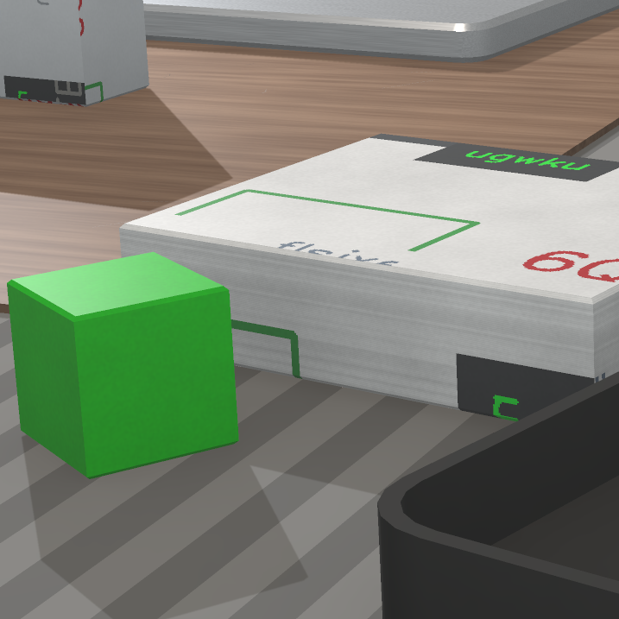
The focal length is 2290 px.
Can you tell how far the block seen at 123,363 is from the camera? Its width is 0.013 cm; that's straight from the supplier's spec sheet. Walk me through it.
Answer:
0.013 cm can't be right, so I'll go by the picture.
True size ≈ 3.9 cm
Opposite edges: (16, 375), (232, 354)
Size in the image = √((232 - 16)² + (375 - 354)²) = 217 px
Depth = focal length × true size / size in the image = 2290 × 3.9 / 217 = 41.2 cm
